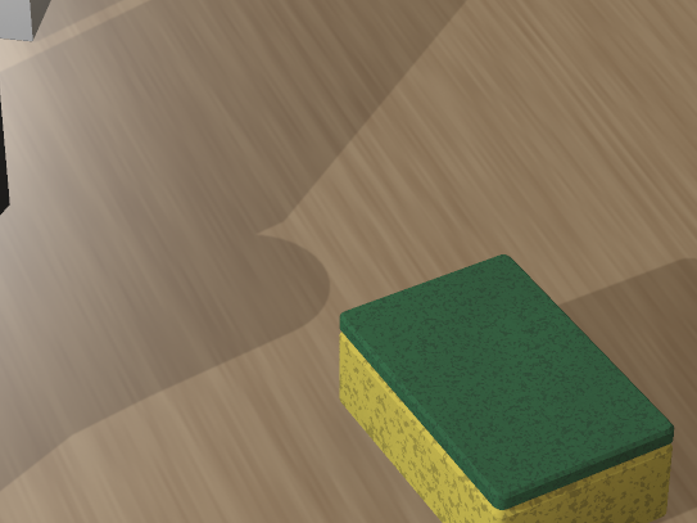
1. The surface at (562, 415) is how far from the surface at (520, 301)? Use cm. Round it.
5 centimetres
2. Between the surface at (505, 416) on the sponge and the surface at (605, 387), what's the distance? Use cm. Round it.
3 centimetres
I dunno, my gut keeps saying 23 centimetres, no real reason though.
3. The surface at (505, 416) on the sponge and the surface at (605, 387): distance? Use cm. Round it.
3 centimetres
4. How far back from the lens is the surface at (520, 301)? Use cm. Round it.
84 centimetres
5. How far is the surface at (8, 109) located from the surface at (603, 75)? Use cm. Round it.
20 centimetres
